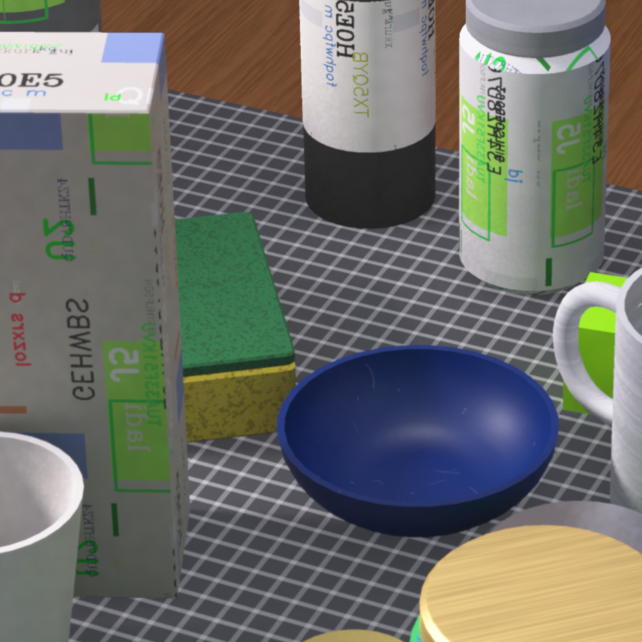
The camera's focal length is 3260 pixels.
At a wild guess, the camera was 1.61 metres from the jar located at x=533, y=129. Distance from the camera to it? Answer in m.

The camera is 1.37 metres from the jar located at x=533, y=129.

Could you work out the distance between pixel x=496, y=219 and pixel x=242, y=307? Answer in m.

Approximately 0.13 metres.

